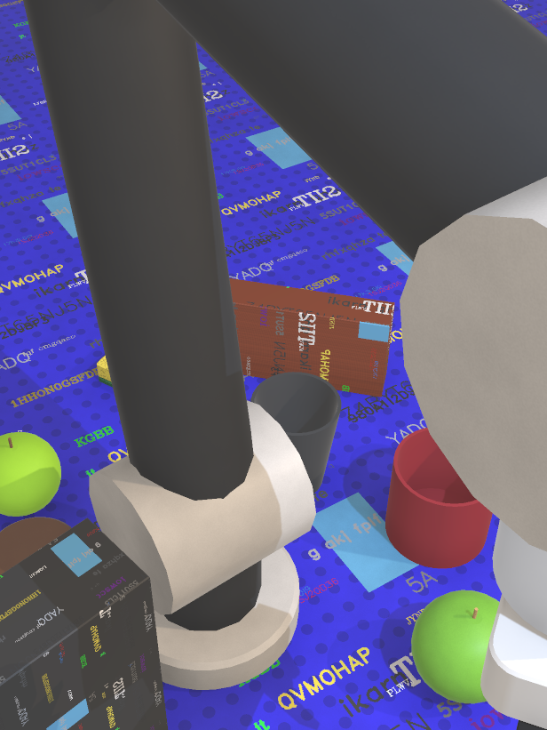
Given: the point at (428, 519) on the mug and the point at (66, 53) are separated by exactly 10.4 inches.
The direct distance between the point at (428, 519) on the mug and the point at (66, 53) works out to 10.4 inches.
